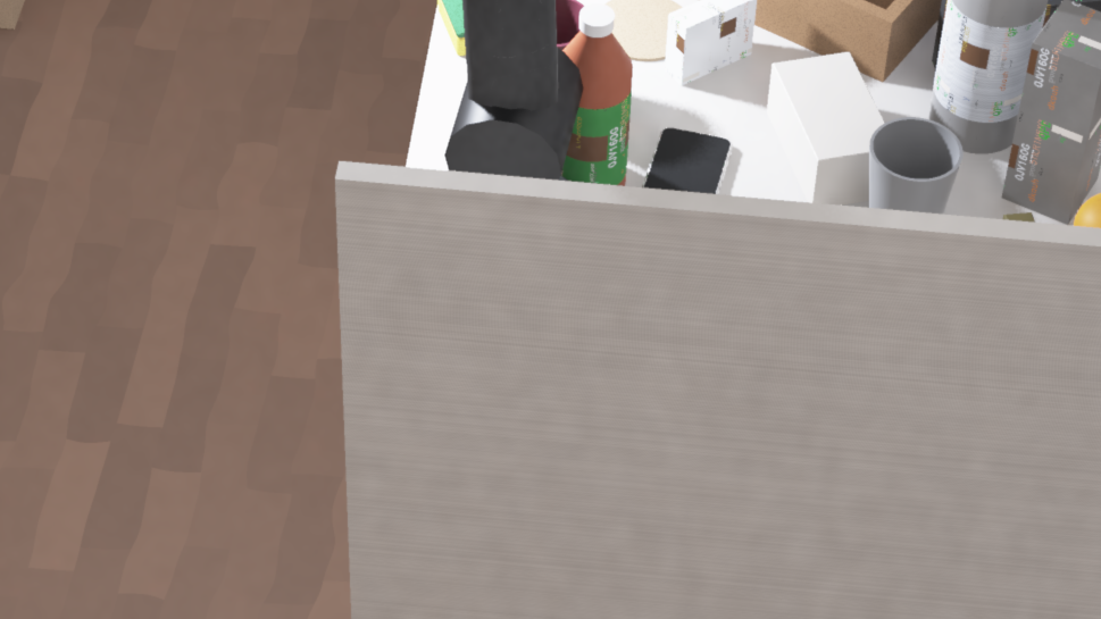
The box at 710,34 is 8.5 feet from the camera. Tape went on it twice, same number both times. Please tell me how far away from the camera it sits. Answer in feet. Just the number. 8.5
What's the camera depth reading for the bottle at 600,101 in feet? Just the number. 7.9
